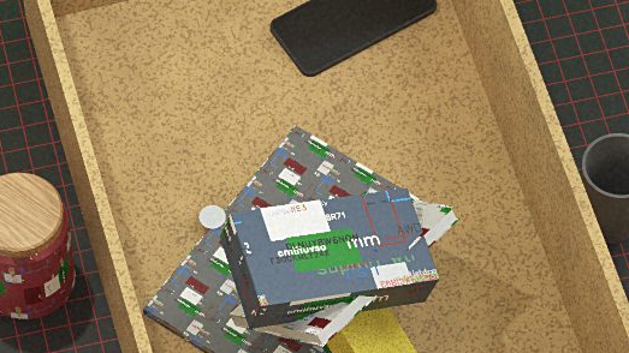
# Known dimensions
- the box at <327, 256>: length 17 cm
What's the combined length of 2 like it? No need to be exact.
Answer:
34 cm.
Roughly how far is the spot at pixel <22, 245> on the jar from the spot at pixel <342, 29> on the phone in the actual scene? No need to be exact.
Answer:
42 cm.
